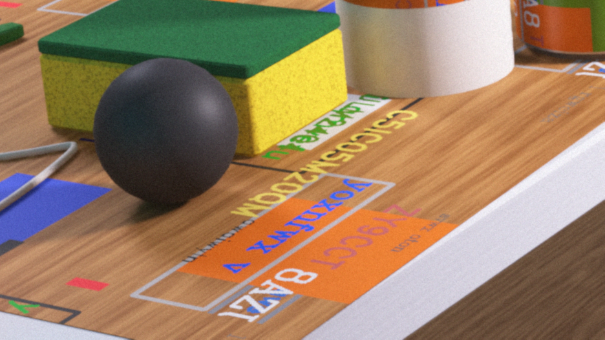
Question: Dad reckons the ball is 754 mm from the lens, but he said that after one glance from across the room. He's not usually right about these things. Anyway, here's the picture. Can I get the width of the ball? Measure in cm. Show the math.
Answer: Depth ≈ 95.1 cm
Opposite edges: (93, 130), (238, 130)
Apparent size = 238 − 93 = 145 px
Focal length ≈ 2460 px
Physical size = depth × apparent size / focal length = 95.1 × 145 / 2460 = 5.6 cm
